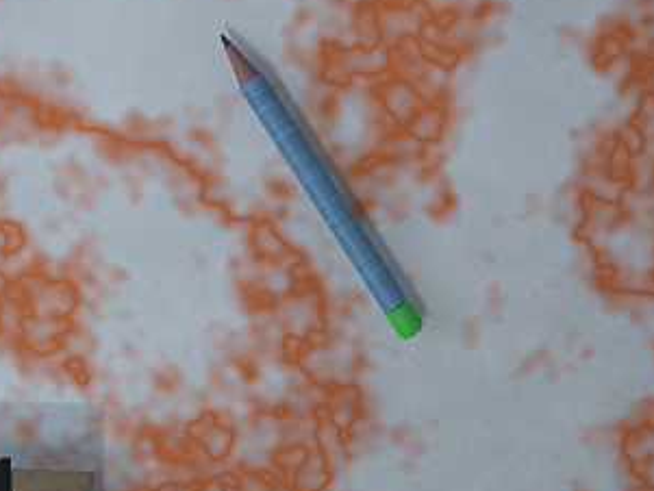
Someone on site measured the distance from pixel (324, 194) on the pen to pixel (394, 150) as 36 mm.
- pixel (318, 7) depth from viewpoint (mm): 373
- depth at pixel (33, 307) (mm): 404
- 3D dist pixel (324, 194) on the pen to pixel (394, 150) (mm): 36
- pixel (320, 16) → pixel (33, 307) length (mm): 180
